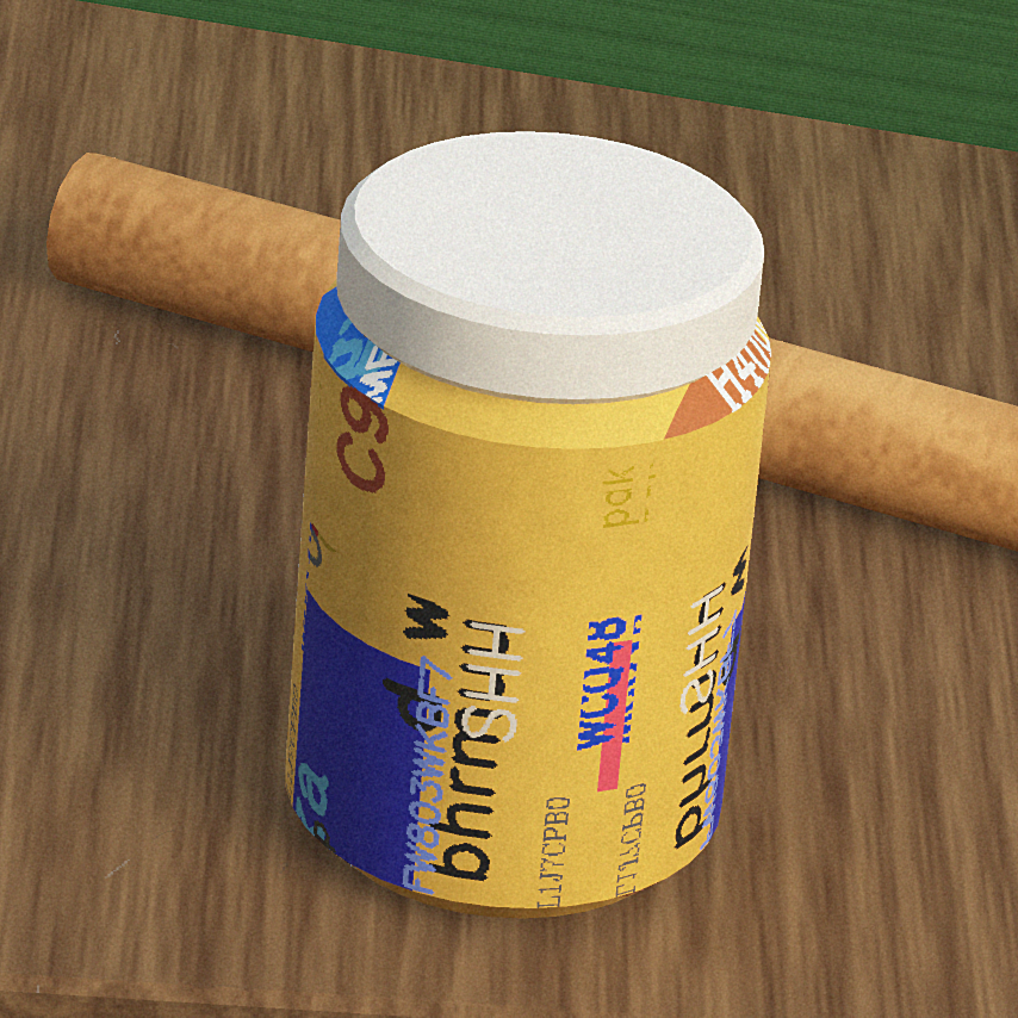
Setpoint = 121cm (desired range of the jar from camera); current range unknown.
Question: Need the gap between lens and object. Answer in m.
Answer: Around 0.925 metres.

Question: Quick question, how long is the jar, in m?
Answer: Around 0.124 metres.

